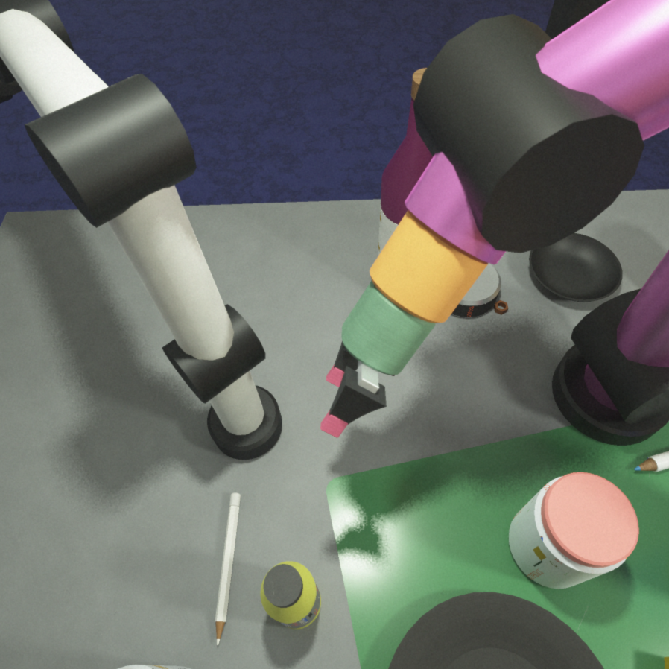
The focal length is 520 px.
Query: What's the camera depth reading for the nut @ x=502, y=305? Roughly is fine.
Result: Roughly 69 centimeters
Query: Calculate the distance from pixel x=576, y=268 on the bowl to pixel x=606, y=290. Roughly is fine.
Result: Roughly 5 centimeters
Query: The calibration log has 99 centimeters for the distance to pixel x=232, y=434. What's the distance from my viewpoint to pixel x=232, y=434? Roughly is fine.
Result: 99 centimeters
